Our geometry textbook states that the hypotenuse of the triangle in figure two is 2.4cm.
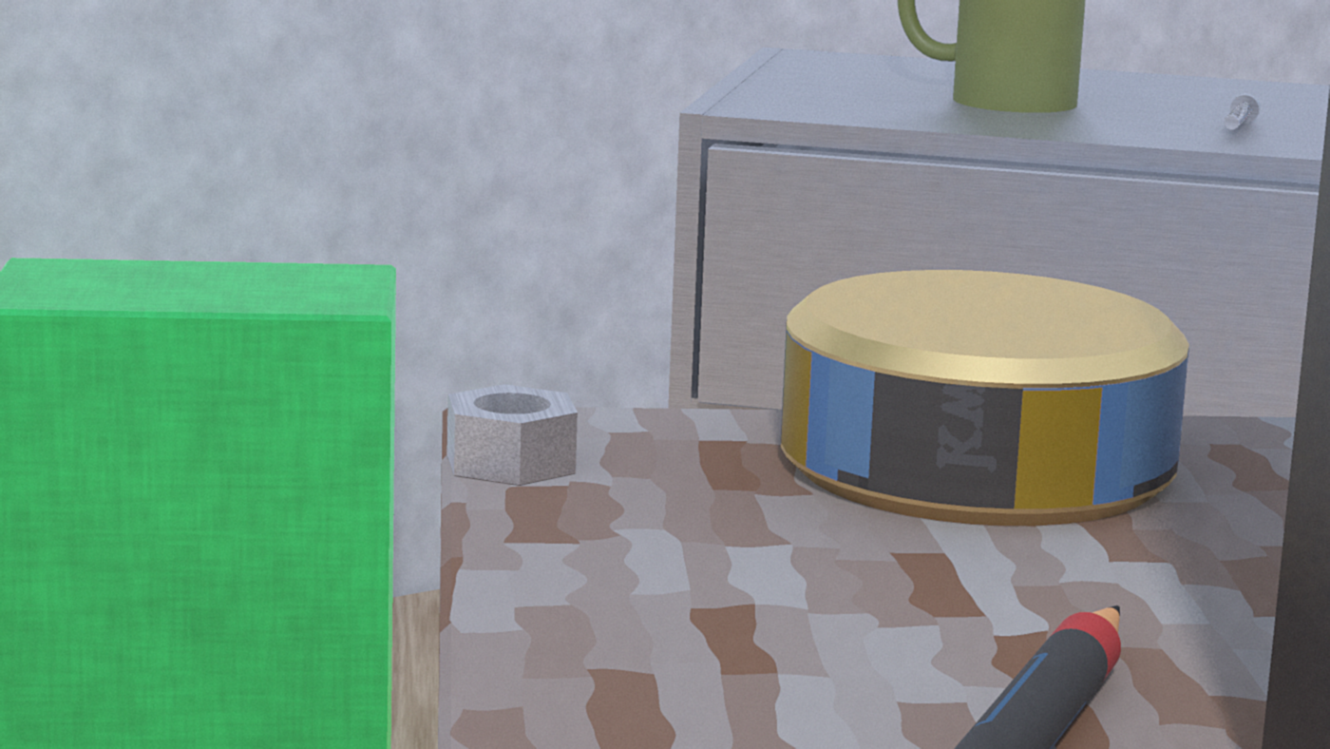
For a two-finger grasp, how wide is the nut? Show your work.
Distance from the camera ≈ 56.1 cm
Edge pixels: (447, 434), (576, 434)
Size in the image = 576 − 447 = 129 px
Focal length ≈ 2700 px
Real size = distance from the camera × size in the image / focal length = 56.1 × 129 / 2700 = 2.7 cm
